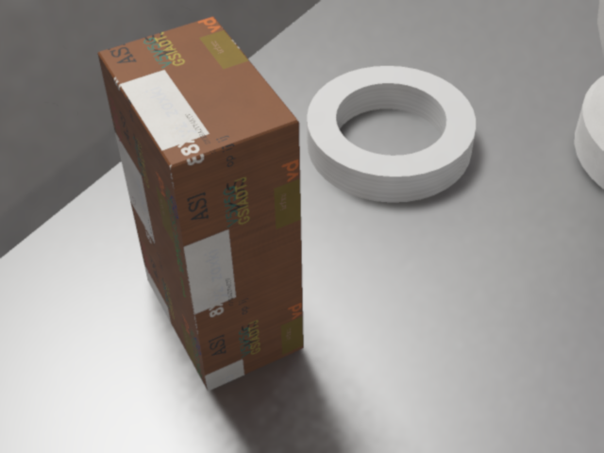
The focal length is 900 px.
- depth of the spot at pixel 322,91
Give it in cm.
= 64.1
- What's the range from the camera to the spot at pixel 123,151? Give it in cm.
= 46.6
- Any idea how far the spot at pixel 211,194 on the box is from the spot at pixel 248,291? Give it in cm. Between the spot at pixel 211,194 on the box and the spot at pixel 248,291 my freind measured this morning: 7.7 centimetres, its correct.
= 7.7
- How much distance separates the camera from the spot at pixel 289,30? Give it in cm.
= 73
